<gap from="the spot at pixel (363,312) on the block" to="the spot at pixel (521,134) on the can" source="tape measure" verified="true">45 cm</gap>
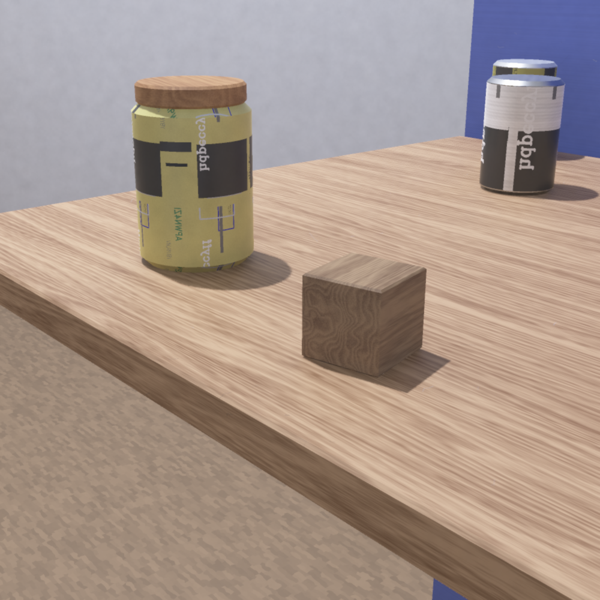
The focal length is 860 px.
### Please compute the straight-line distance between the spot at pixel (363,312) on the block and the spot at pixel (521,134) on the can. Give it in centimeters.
45 cm

